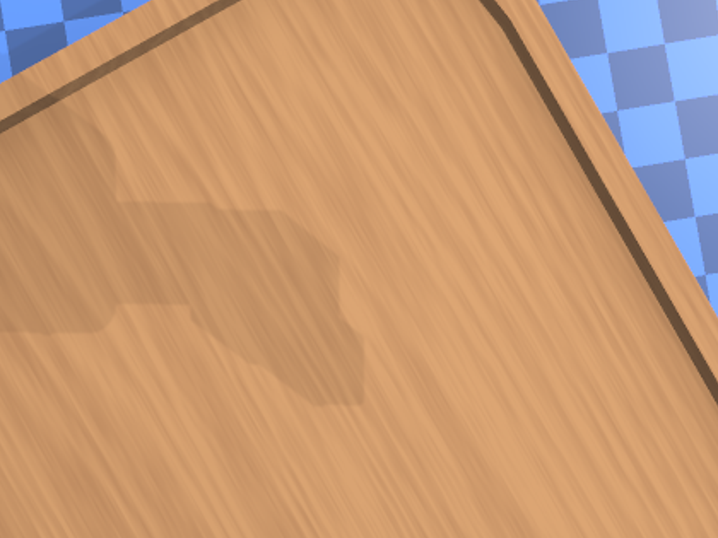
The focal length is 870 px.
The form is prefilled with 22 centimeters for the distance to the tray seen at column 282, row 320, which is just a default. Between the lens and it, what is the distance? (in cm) Somewhere near 19 centimeters.
